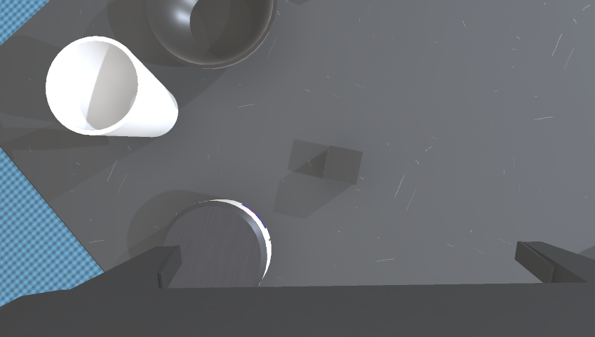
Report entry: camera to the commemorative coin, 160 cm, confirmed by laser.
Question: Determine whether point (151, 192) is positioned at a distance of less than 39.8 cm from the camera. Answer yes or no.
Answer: yes

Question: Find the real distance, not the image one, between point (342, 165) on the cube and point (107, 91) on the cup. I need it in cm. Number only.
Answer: 19.6

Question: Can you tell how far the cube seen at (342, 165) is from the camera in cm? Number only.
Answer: 27.9

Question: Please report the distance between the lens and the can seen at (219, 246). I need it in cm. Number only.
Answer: 27.3

